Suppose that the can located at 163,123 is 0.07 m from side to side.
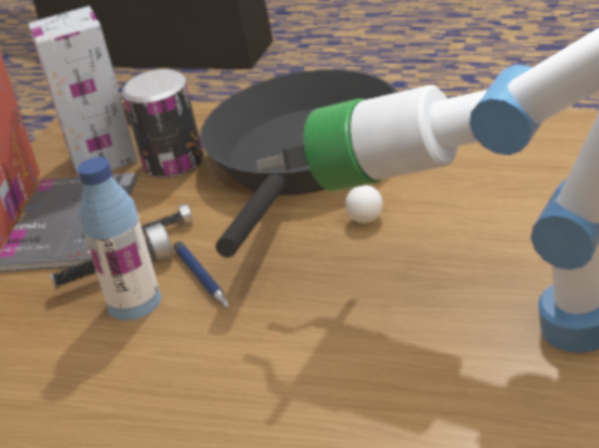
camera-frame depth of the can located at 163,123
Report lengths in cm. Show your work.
Actual size = 7.0 cm (your figure)
Edge pixels: (133, 131), (195, 116)
Size in pixels = sqrt((195 - 133)^2 + (131 - 116)^2) = 64 px
Focal length ≈ 1260 px
Distance from the camera = focal length * actual size / size in pixels = 1260 * 7.0 / 64 = 137.8 cm
